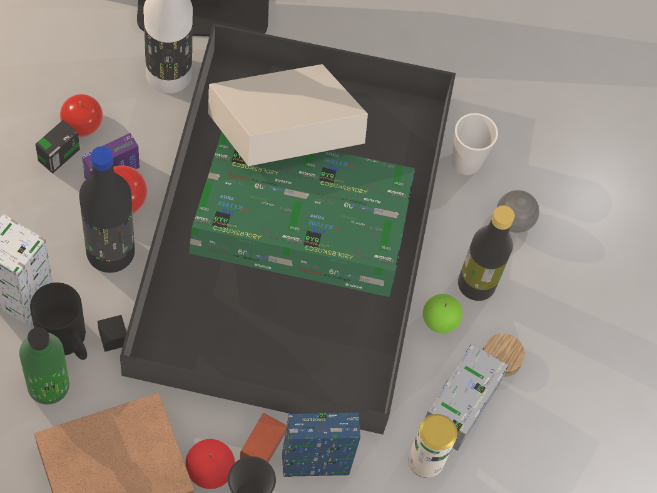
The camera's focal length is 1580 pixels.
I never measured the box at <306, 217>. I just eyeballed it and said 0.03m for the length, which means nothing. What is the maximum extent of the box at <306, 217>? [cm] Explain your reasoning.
Depth: about 239.7 cm
Opposite edges: (203, 190), (402, 232)
Apparent span = sqrt((402 - 203)^2 + (232 - 190)^2) = 203 px
Physical span = depth * apparent span / focal length = 239.7 * 203 / 1580 = 30.8 cm
